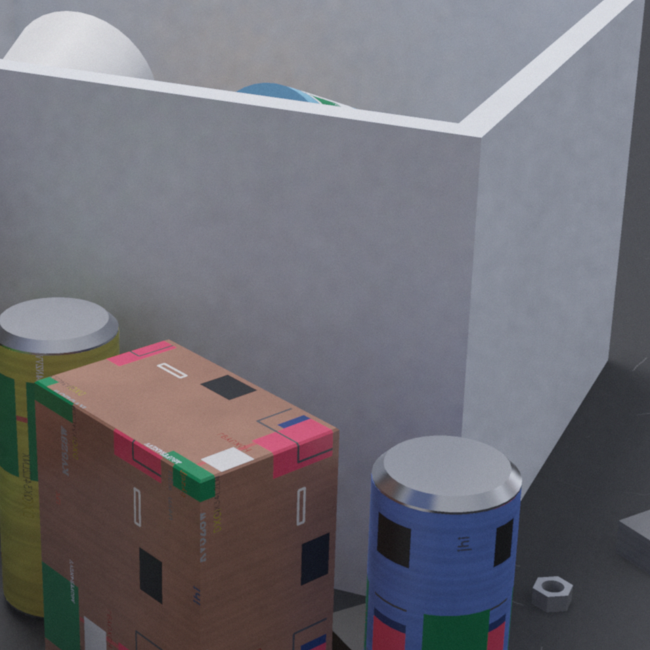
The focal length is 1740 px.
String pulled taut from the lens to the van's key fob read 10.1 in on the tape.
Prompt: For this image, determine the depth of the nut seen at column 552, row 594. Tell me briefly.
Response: Roughly 30.3 in.

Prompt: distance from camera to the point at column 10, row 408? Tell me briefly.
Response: Depth: 28.1 in.

